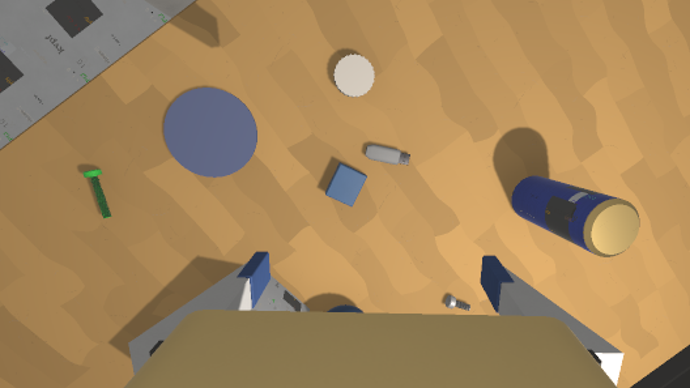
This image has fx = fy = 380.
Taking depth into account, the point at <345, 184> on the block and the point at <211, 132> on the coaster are 147 mm apart.
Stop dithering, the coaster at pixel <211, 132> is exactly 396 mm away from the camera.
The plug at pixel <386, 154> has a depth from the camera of 406 mm.
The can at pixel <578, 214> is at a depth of 319 mm.
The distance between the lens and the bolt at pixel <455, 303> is 444 mm.
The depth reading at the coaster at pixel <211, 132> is 396 mm.
